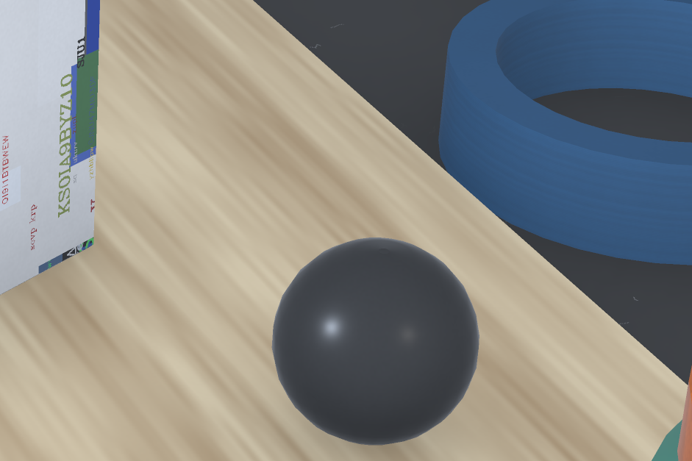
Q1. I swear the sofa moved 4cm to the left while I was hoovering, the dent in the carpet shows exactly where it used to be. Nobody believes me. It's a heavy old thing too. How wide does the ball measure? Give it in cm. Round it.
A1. 4cm.

